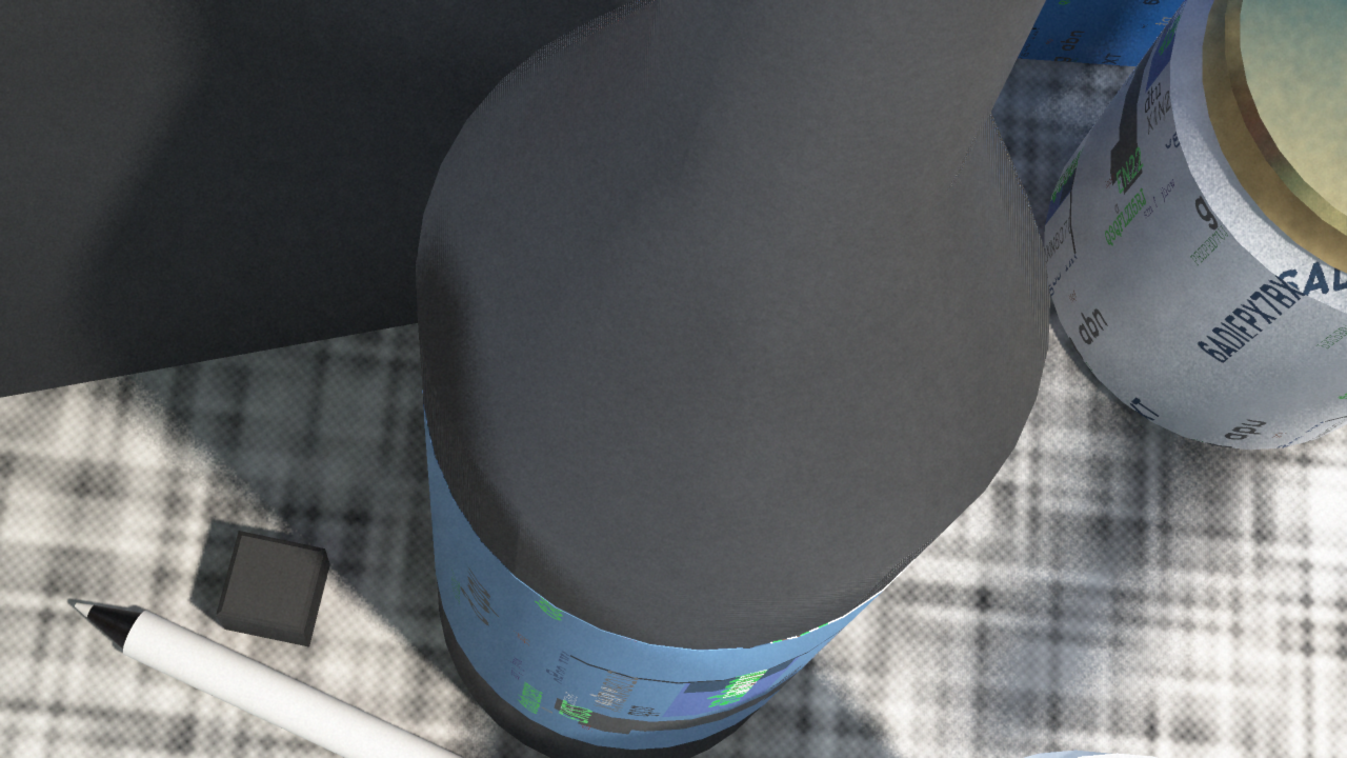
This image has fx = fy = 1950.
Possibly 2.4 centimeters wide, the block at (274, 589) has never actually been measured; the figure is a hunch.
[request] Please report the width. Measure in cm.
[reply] approx. 1.9 centimeters
